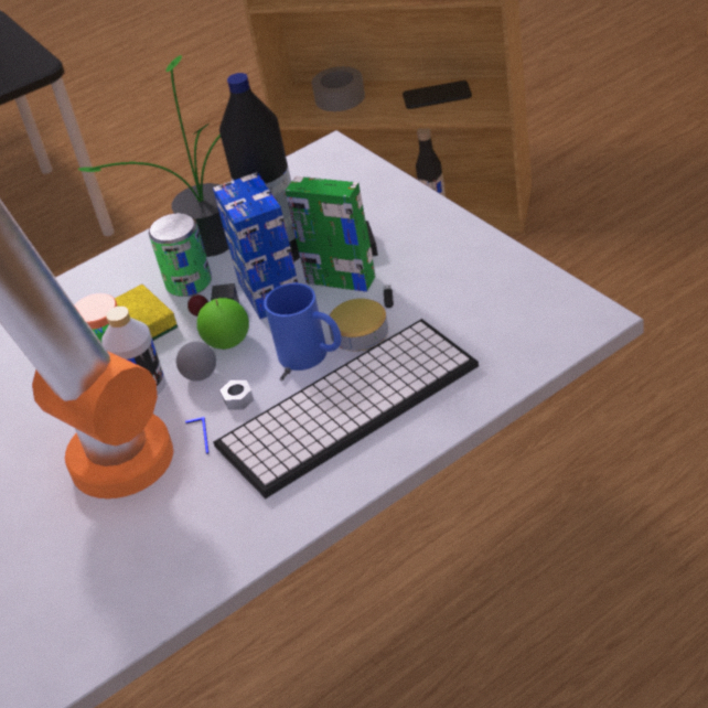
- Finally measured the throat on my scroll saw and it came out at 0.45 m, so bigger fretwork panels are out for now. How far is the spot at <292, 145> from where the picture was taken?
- 3.11 m
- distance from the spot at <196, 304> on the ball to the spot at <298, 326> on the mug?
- 0.22 m
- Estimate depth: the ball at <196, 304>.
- 1.99 m
